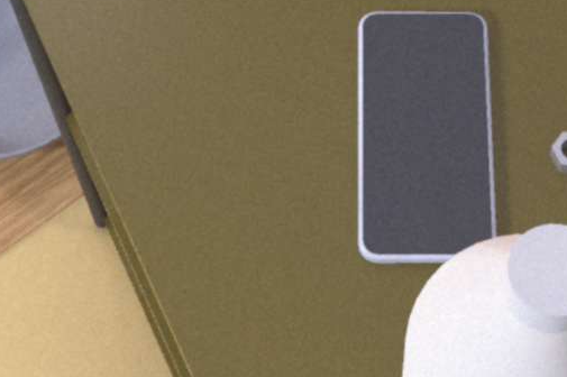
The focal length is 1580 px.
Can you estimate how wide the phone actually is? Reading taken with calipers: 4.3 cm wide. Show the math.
True size ≈ 4.3 cm (as stated)
So the width is 4.3 cm.
